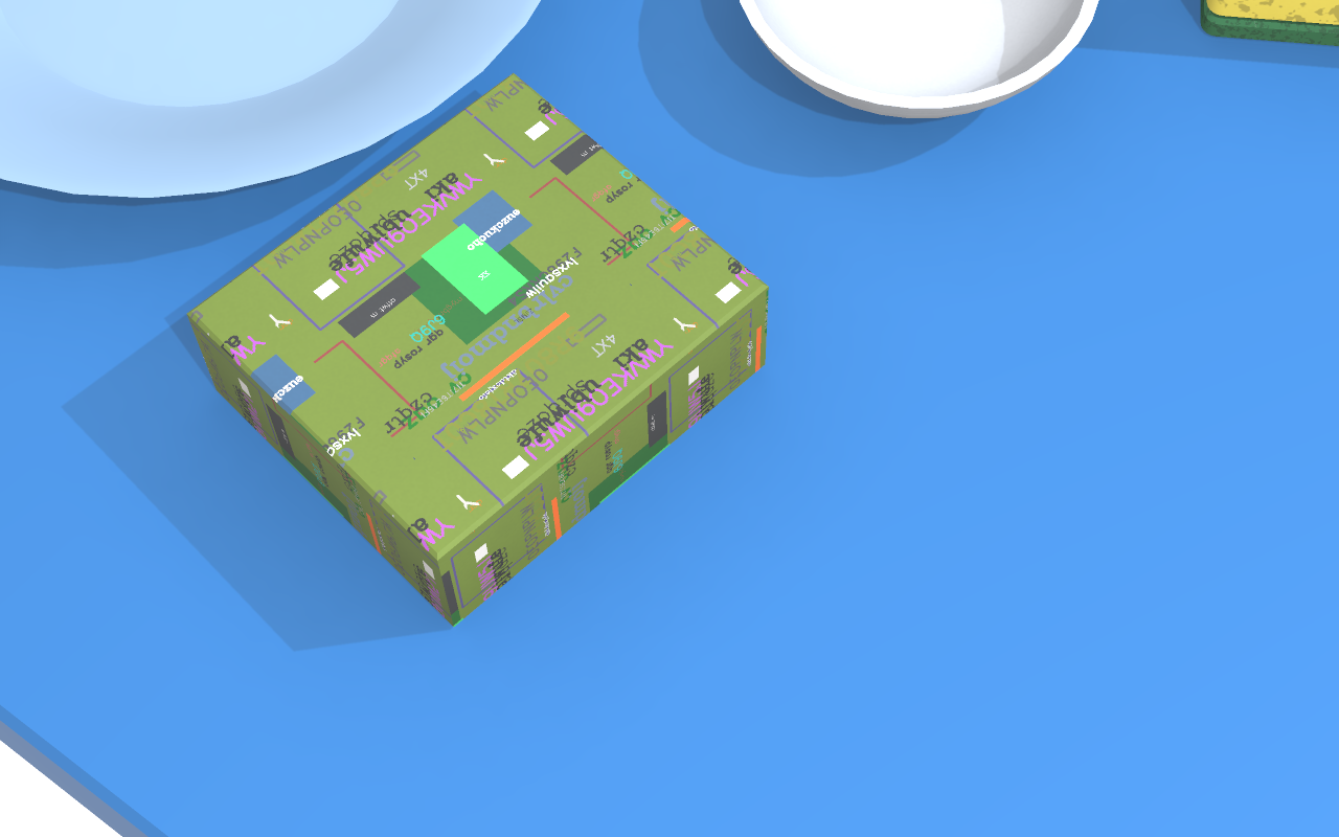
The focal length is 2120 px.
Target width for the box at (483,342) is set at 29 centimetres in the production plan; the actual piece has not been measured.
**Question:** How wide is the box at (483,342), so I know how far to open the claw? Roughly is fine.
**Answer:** 9 centimetres

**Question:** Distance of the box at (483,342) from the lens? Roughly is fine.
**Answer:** 41 centimetres

